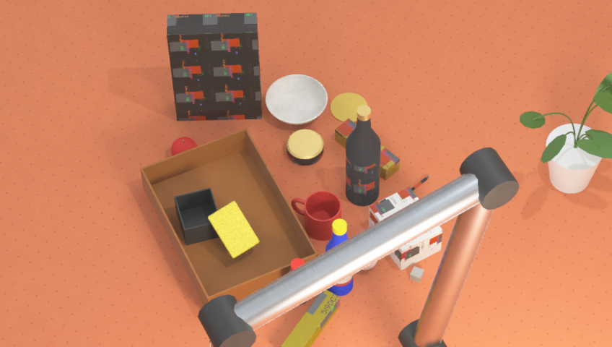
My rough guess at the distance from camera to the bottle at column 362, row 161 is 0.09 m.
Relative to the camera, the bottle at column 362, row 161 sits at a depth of 3.8 m.
